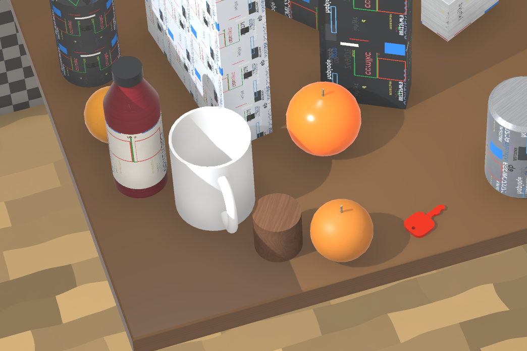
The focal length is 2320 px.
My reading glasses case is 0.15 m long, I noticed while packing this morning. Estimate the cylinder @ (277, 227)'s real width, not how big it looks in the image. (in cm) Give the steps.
Distance ≈ 228.4 cm
Opposite edges: (253, 229), (301, 226)
Size in pixels = √((301 − 253)² + (229 − 226)²) = 48 px
True size = distance × size in pixels ÷ focal length = 228.4 × 48 ÷ 2320 = 4.7 cm
